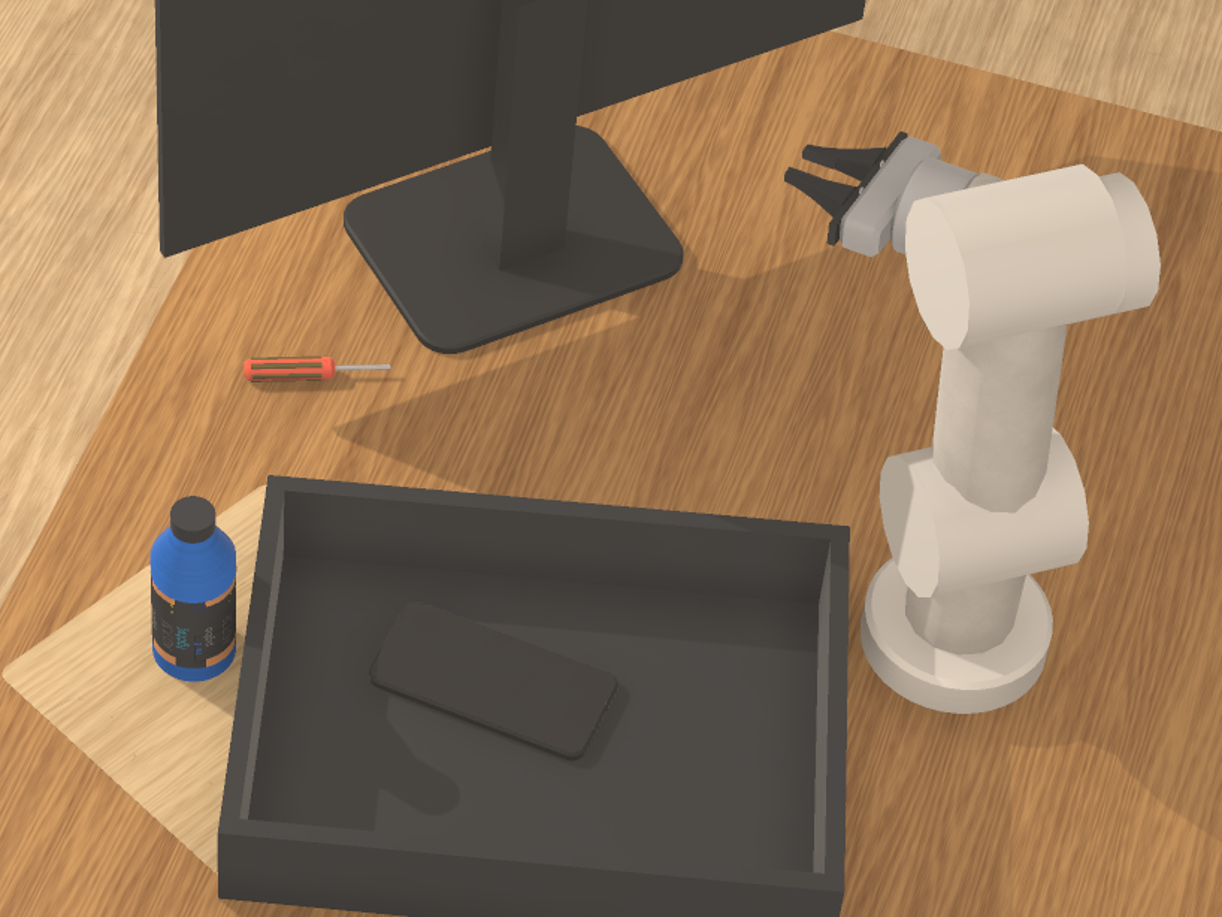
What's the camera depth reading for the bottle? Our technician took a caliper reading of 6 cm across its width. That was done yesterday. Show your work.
Actual size ≈ 6.0 cm (as stated)
Edges: (151, 588), (235, 588)
Size in pixels = 235 − 151 = 84 px
Focal length ≈ 3940 px
Distance from the camera = focal length × actual size / size in pixels = 3940 × 6.0 / 84 = 281.4 cm
